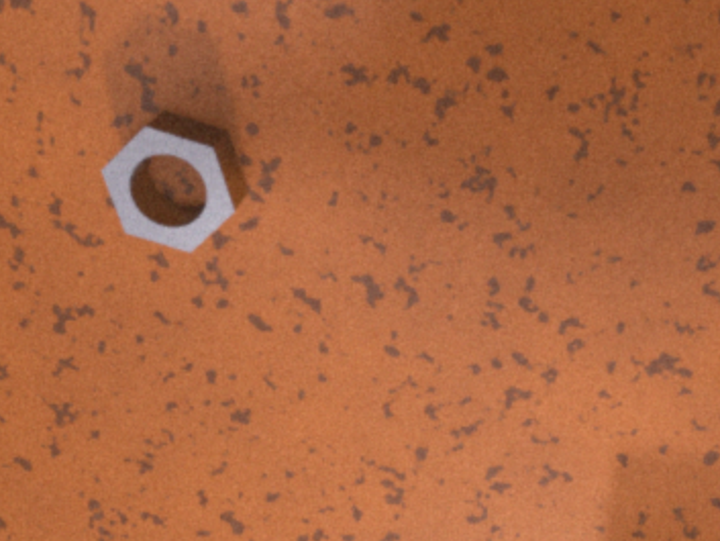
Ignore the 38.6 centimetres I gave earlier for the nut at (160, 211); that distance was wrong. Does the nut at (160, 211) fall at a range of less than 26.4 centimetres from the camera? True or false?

true

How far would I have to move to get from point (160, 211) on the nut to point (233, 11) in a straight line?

approximately 3.6 centimetres

